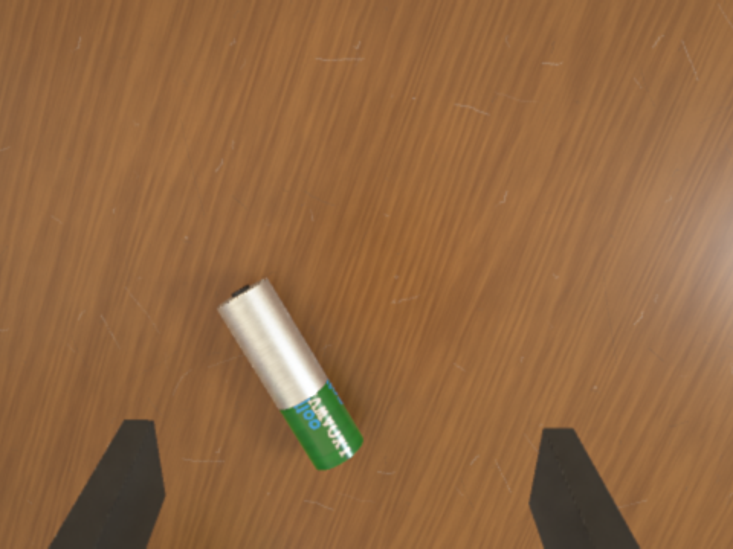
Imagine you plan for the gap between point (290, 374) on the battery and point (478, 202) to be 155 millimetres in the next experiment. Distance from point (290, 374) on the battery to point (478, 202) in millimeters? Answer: 90 millimetres
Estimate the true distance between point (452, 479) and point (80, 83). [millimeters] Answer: 203 millimetres
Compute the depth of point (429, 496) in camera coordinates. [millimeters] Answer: 238 millimetres
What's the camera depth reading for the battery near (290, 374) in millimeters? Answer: 209 millimetres
